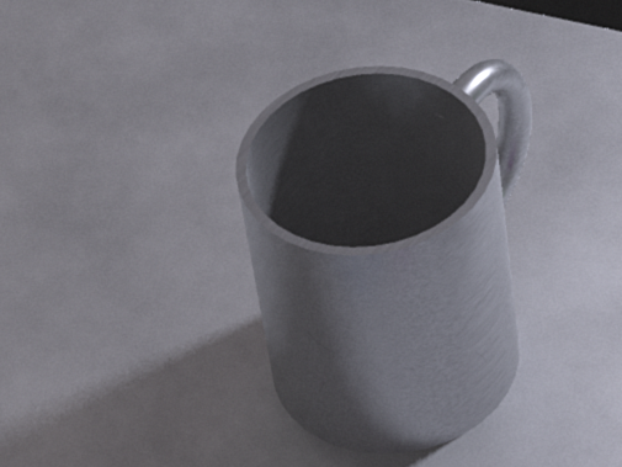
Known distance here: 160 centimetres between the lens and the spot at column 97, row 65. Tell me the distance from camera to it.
160 centimetres.
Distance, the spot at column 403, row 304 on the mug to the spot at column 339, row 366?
4.2 centimetres.
